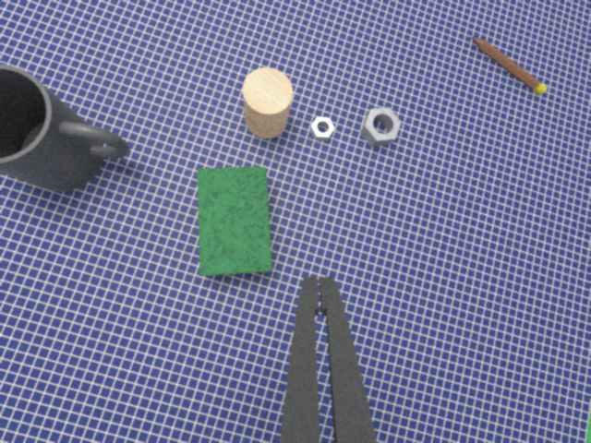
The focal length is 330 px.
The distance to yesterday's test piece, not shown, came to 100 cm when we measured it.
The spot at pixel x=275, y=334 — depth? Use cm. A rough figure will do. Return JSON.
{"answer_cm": 30}

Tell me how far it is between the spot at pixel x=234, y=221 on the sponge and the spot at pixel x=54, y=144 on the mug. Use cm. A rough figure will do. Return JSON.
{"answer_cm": 14}

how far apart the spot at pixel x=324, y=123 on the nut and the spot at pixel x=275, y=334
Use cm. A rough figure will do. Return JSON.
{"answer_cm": 20}

